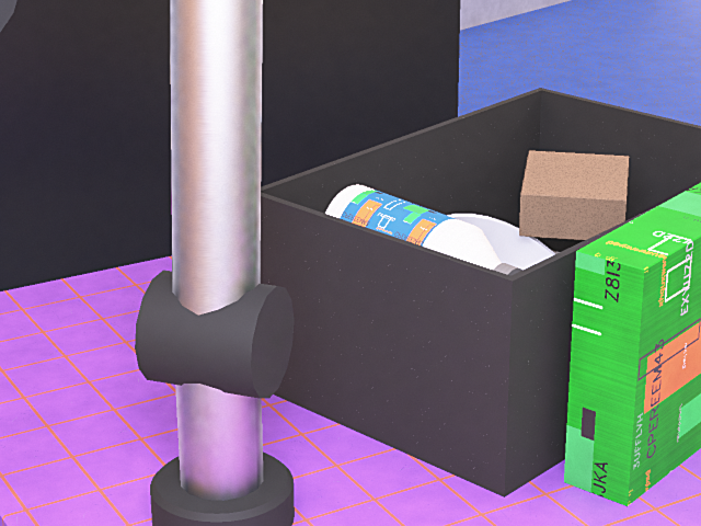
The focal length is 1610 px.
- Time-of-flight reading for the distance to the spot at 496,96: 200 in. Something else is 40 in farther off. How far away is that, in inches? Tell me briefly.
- That comes to 240 in.
